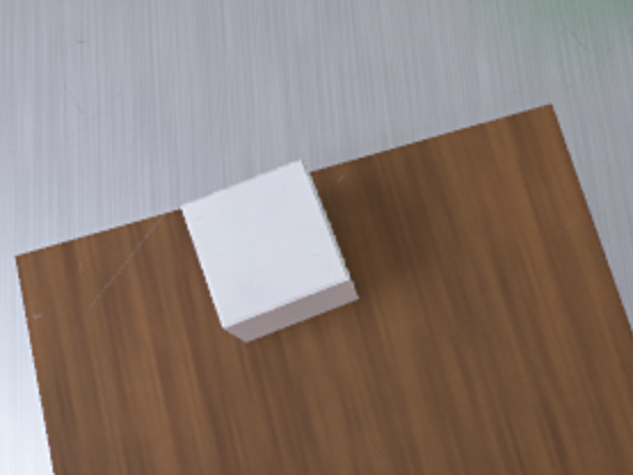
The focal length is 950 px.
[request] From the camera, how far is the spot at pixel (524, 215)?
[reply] 331 millimeters
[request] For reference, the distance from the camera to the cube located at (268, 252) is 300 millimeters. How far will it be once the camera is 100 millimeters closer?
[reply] 200 millimeters
